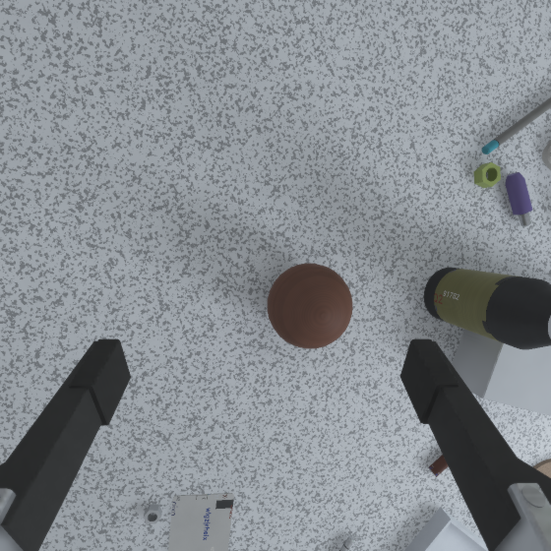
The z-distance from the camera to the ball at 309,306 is 22 cm.
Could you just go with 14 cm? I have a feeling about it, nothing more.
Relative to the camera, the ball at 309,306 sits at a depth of 22 cm.
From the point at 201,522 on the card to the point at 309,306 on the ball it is 23 cm.
